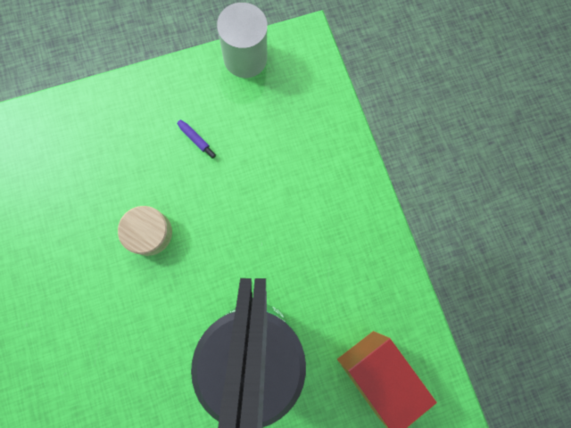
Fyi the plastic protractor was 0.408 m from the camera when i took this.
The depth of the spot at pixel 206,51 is 0.398 m.
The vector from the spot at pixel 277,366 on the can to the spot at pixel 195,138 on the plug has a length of 0.221 m.
